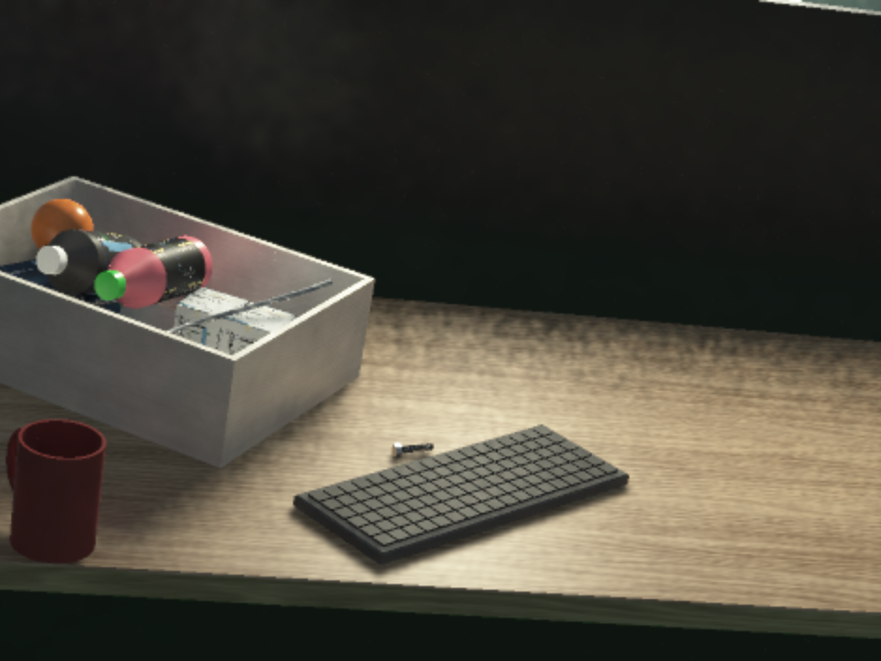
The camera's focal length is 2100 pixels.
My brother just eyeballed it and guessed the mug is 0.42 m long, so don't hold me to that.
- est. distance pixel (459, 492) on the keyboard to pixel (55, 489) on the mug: 0.44 m
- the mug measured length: 0.13 m
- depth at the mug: 1.86 m
